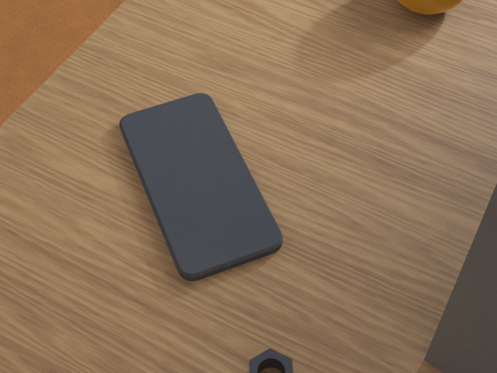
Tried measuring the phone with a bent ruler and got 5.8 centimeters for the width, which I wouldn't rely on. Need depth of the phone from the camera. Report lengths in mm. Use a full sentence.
The phone sits 537 millimetres from the camera.
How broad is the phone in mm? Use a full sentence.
The span of the phone from edge to edge is 74 millimetres.
